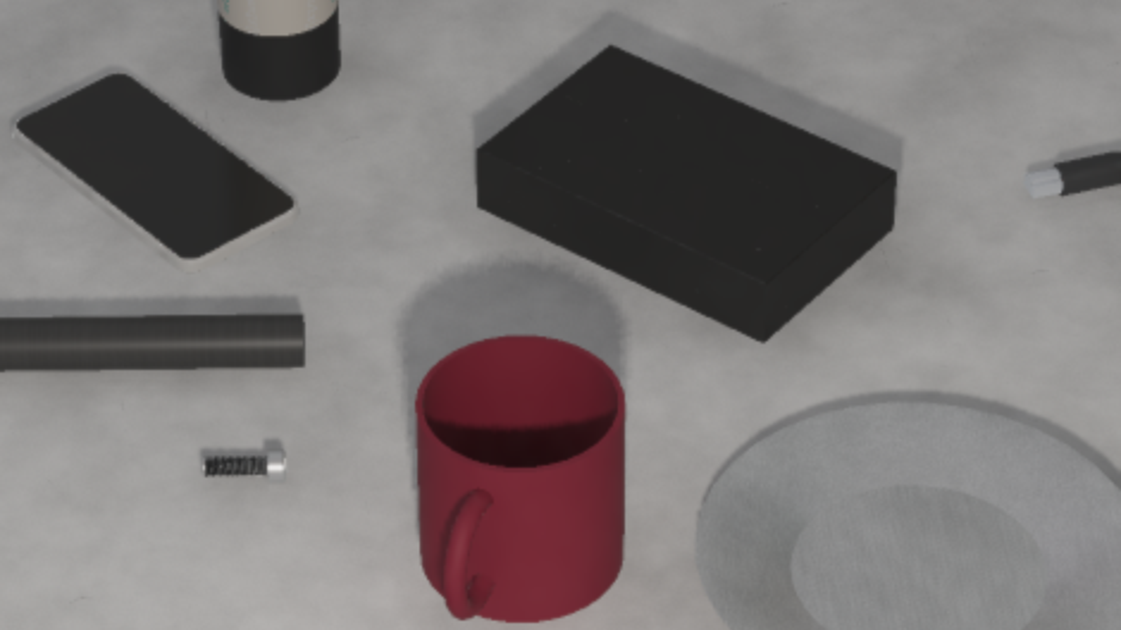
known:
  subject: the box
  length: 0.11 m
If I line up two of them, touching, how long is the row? 0.22 m
